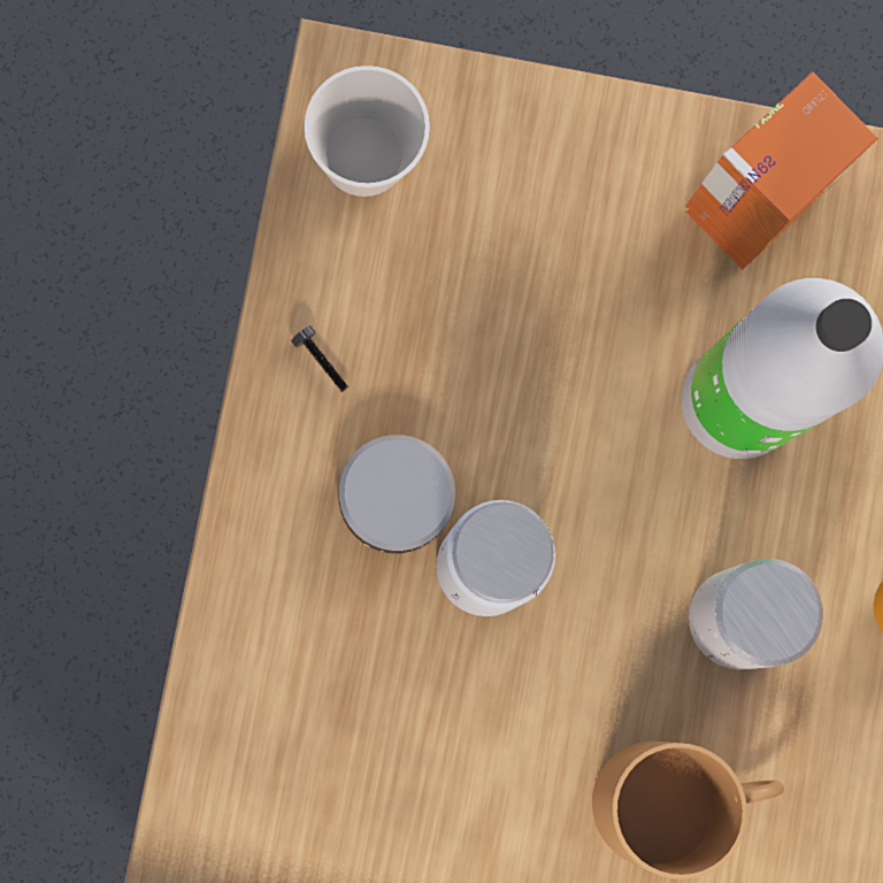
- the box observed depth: 1.4 m
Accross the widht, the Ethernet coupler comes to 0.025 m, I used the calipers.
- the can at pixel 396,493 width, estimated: 0.08 m
